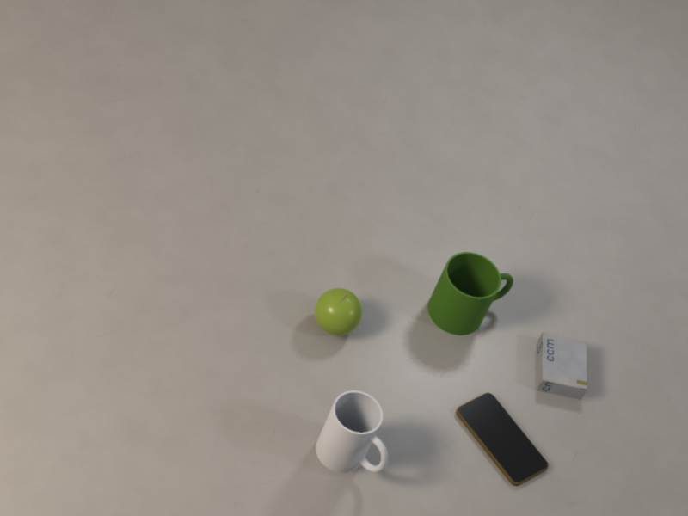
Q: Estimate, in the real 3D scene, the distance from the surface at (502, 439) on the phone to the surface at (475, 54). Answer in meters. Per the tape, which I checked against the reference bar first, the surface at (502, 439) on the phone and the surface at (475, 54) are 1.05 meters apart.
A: 1.05 meters
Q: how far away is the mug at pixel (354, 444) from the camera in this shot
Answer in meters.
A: 2.89 meters
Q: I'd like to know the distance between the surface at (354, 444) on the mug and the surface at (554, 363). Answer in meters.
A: 0.51 meters
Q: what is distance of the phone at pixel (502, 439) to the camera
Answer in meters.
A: 3.08 meters
